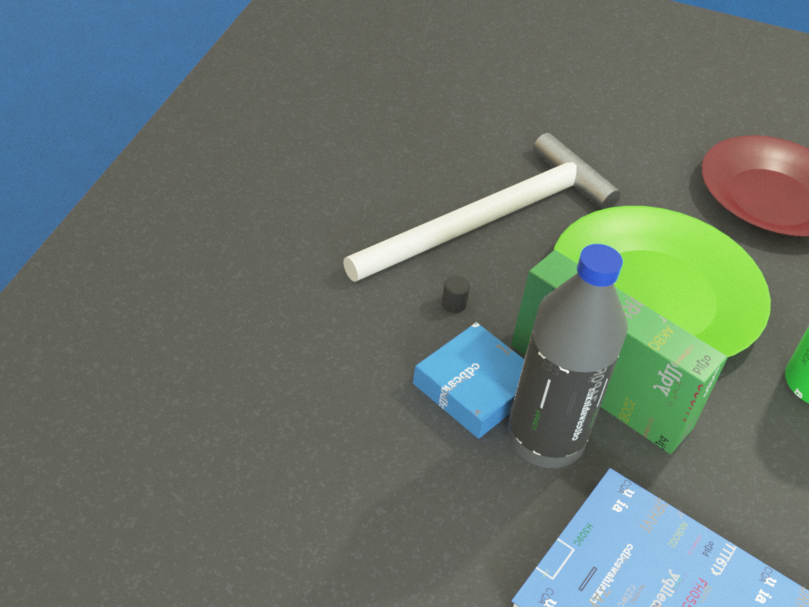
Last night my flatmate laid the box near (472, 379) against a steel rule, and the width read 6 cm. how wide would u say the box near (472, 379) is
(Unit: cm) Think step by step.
True span ≈ 6.0 cm (your figure)
Answer: 6.0 cm
